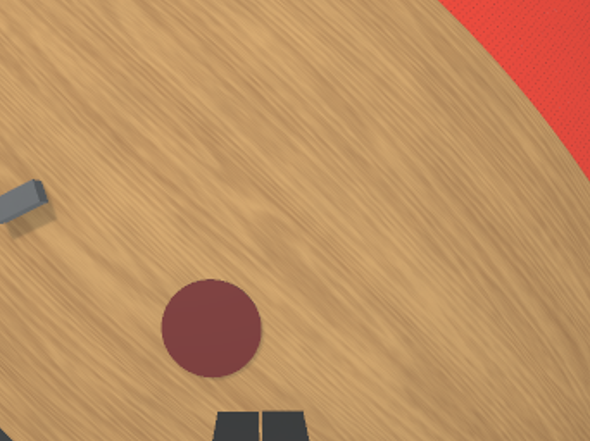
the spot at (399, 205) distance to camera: 42.1cm
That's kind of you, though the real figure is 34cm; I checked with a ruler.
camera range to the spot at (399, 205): 34cm
